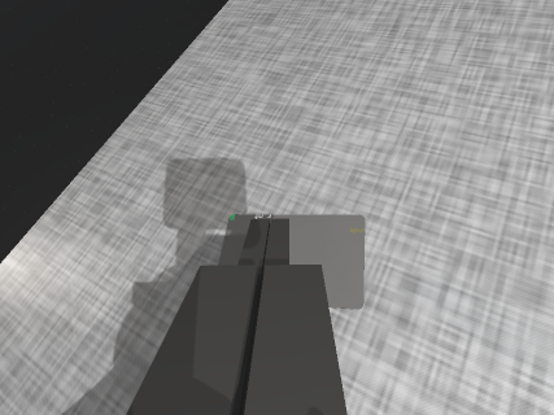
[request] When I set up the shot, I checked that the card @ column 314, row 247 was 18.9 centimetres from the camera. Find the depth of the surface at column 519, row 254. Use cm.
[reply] roughly 15.9 cm
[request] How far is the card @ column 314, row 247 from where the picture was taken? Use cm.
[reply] 18.9 cm
